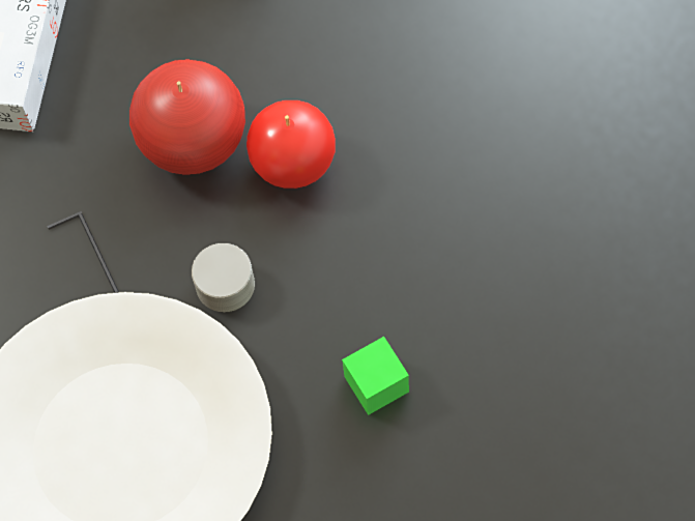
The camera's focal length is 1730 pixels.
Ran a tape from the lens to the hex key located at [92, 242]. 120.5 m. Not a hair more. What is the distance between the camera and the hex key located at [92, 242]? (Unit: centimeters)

That 120.5 m doesn't fit this picture. I'd estimate 120.5 centimeters.

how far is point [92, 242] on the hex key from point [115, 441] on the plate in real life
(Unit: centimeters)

14.7 centimeters

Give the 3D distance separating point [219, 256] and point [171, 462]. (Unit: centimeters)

14.2 centimeters

